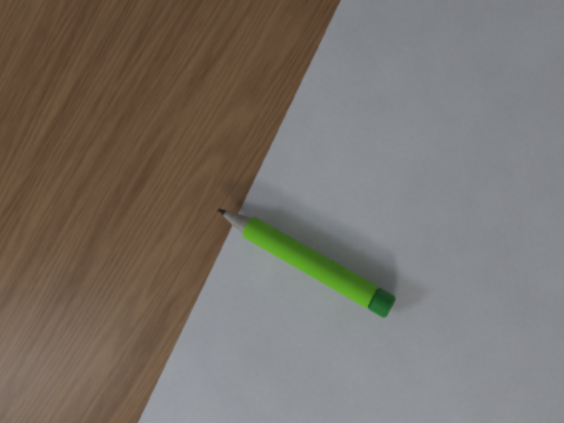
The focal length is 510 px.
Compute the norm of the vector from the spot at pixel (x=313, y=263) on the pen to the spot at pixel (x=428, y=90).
8.5 cm
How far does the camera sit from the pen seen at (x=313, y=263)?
21 cm
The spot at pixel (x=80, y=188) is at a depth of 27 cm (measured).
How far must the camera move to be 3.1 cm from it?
23.9 cm
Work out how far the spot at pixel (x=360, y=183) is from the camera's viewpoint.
22.4 cm
